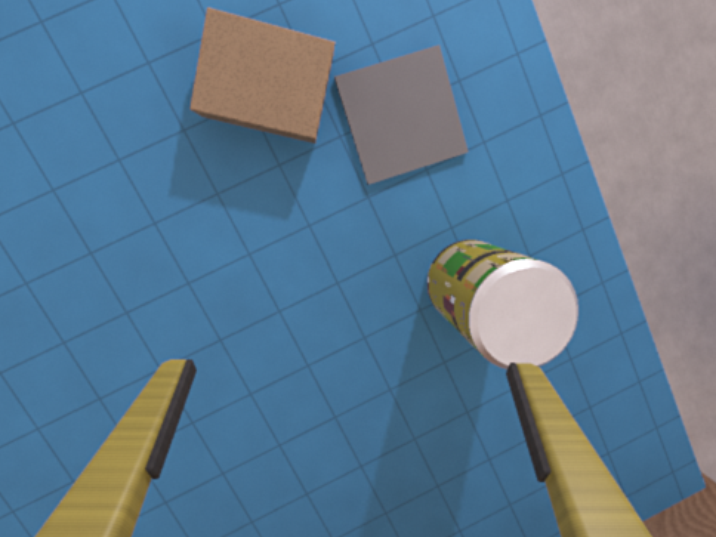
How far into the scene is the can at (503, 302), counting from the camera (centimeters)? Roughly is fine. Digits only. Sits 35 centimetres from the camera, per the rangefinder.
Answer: 35
